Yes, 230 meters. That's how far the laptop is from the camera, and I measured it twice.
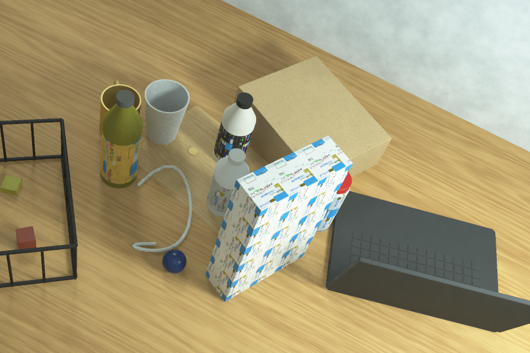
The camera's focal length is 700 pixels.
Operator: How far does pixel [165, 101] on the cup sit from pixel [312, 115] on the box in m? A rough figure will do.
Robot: Roughly 0.3 meters
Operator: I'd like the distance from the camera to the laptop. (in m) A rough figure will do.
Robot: 230 meters can't be right. It looks like about 1.4 meters.
